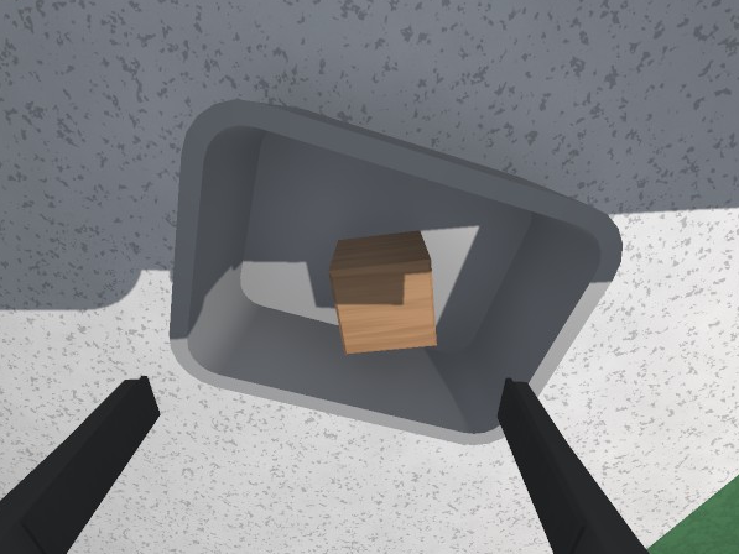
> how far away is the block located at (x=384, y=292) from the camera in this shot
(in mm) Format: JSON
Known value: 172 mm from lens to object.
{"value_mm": 172}
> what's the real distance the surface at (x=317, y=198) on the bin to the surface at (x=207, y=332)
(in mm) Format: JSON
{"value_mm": 95}
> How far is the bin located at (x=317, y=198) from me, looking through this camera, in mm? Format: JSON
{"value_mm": 203}
